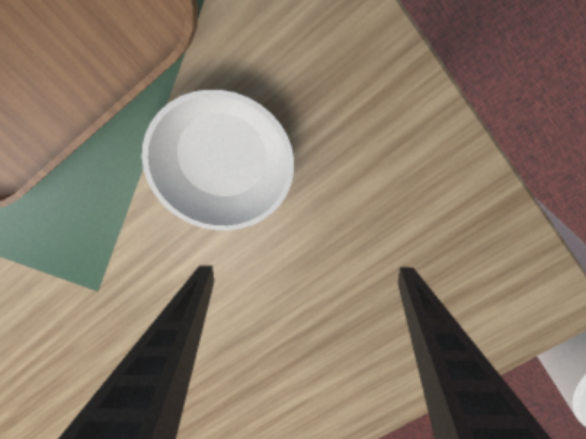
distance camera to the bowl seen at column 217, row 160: 242 mm
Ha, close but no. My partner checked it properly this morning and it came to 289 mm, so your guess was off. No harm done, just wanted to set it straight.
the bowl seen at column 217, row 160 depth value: 289 mm
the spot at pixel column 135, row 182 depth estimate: 303 mm
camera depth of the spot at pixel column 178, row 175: 292 mm
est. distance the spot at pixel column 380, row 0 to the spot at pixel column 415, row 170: 110 mm
